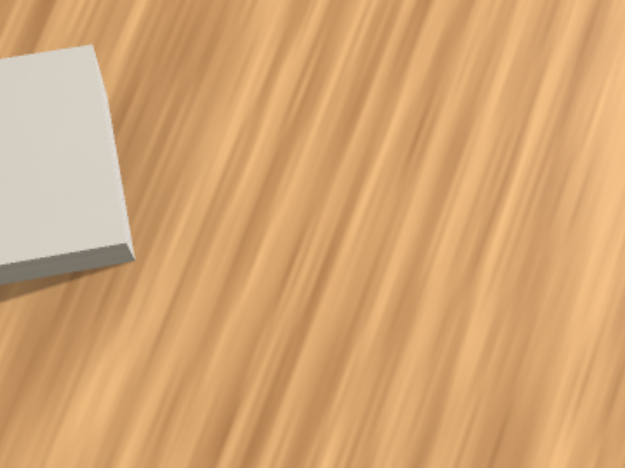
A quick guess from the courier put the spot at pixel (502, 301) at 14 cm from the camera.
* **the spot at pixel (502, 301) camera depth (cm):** 28
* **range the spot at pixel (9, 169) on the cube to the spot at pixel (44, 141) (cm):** 1
